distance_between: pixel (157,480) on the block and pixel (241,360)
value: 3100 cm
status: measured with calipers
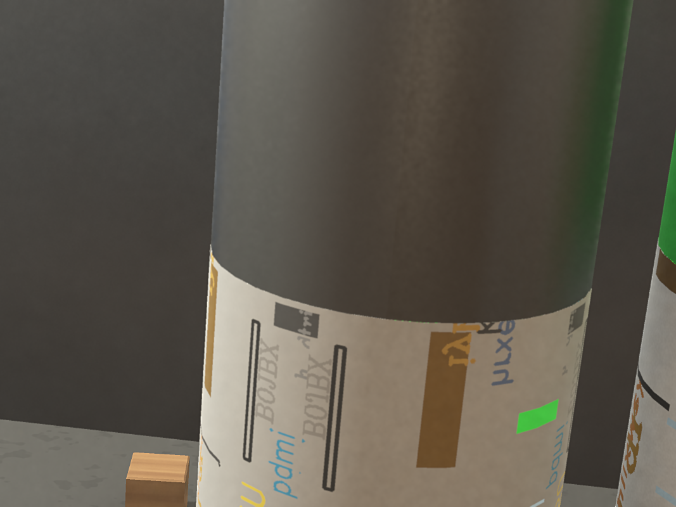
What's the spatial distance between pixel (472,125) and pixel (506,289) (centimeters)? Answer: Approximately 3.5 cm.
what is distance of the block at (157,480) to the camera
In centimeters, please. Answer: Approximately 47.3 cm.
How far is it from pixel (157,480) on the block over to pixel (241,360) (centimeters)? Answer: Roughly 20.7 cm. The 3100 cm figure must have the wrong number or unit.
